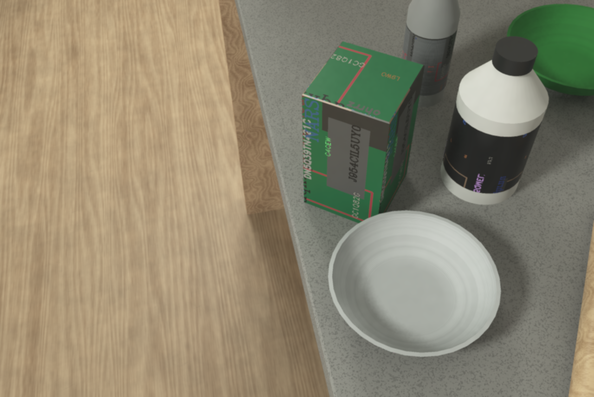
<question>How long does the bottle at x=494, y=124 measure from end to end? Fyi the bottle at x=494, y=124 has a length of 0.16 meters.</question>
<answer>0.16 meters</answer>
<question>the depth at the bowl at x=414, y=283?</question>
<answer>Around 0.548 meters</answer>
